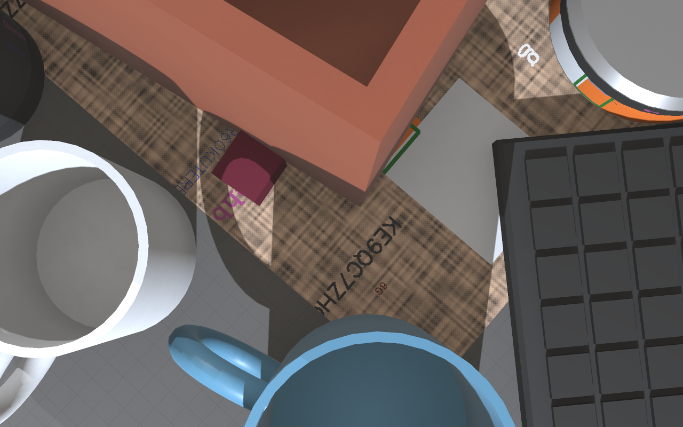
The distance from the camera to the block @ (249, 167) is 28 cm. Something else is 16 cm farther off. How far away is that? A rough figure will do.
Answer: 44 cm
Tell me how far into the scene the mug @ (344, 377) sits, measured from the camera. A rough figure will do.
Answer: around 29 cm
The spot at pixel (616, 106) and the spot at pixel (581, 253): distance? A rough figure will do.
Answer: around 5 cm
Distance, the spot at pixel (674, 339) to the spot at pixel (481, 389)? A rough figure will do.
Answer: around 10 cm
